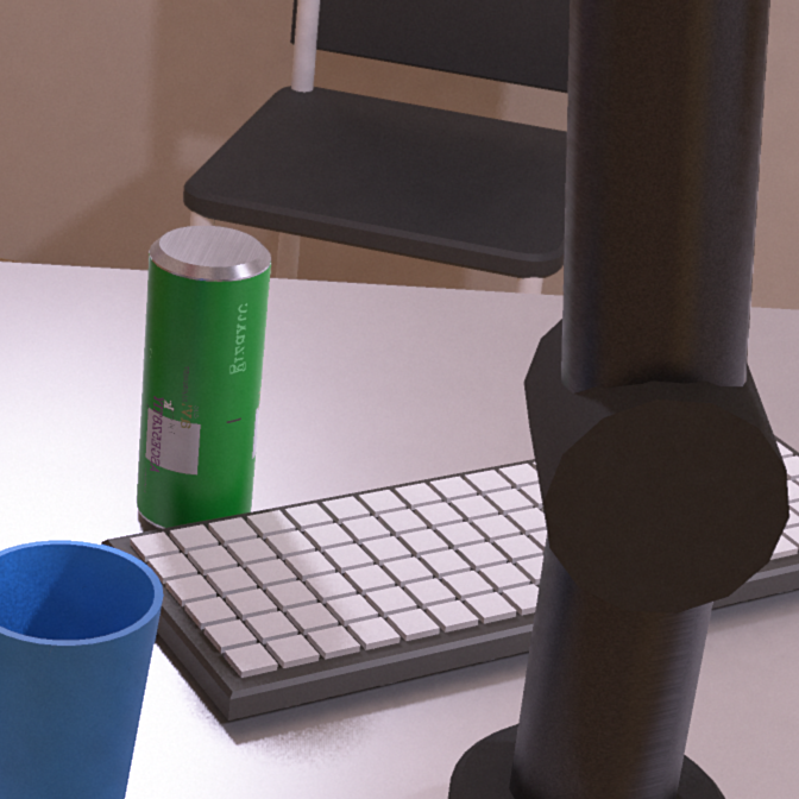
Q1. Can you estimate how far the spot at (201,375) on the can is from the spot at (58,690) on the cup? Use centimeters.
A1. 24.3

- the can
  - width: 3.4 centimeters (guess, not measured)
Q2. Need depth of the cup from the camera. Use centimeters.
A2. 78.6

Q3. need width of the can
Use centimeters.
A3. 5.2

